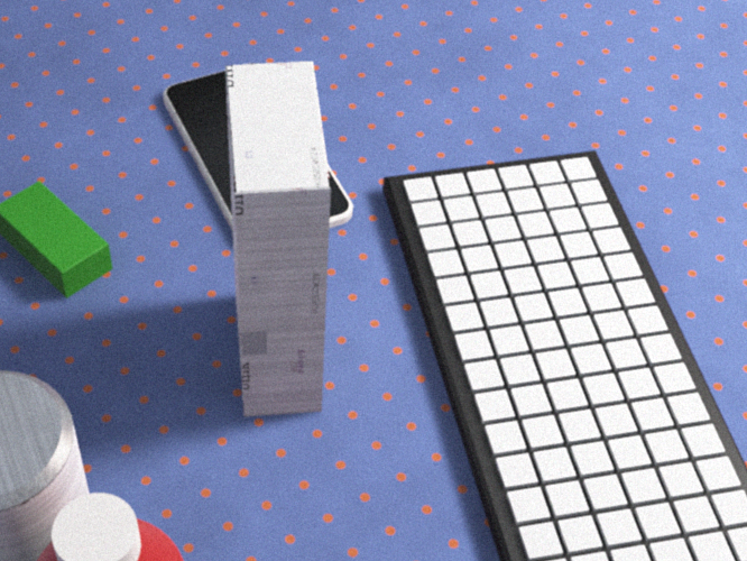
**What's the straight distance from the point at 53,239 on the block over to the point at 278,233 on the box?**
197 millimeters or so.

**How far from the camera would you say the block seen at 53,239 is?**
Roughly 692 millimeters.

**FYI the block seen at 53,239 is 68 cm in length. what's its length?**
I think there's been a mix-up: it looks like 68 millimeters, not 68 cm.

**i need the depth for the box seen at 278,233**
Roughly 541 millimeters.

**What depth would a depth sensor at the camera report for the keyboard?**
Maybe 607 millimeters.

